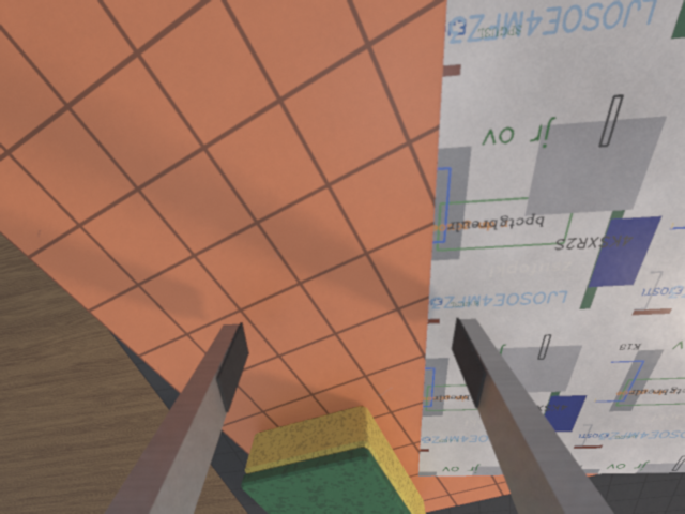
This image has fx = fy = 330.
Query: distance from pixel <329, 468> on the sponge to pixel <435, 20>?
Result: 17.4 cm
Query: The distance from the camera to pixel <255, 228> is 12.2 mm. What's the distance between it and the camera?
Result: I think there's been a mix-up: it looks like 12.2 cm, not 12.2 mm.
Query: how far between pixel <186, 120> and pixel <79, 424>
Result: 192.6 cm
